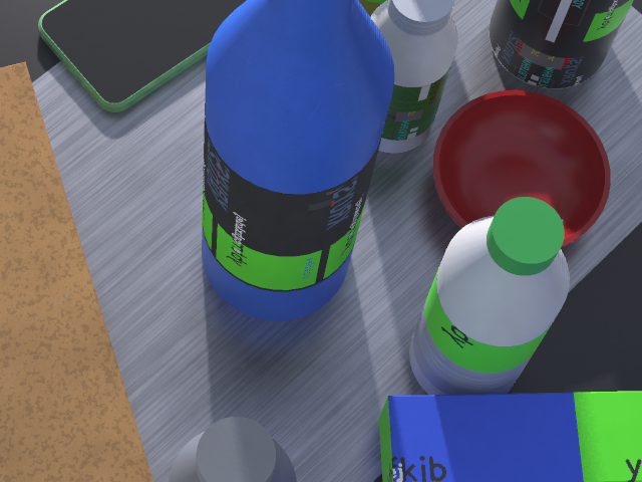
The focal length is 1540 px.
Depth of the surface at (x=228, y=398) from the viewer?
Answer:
75.5 cm
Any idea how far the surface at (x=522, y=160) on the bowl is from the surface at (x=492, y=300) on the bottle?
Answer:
18 cm
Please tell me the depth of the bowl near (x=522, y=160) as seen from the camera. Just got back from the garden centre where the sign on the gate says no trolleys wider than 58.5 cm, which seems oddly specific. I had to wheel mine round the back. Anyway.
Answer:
81.5 cm
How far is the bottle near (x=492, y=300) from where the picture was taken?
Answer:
65.2 cm
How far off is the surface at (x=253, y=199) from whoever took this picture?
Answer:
64.9 cm
